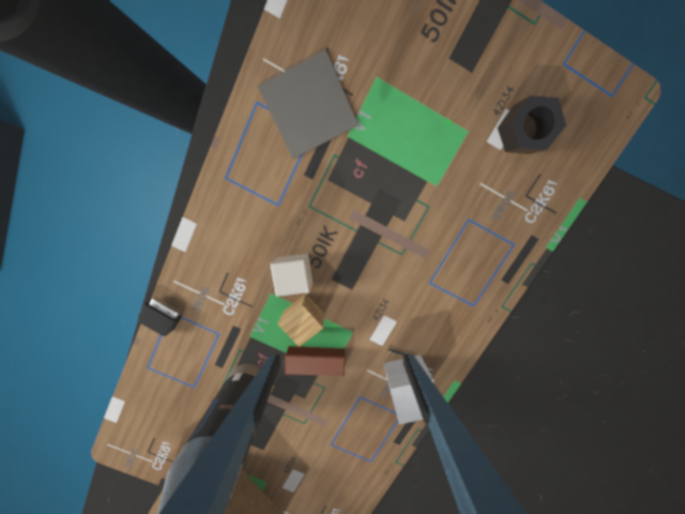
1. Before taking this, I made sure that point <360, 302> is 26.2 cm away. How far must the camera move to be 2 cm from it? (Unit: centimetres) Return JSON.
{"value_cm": 24.2}
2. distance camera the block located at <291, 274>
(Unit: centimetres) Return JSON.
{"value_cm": 22.5}
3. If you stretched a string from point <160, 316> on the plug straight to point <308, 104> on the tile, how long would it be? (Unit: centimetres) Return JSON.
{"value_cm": 23.4}
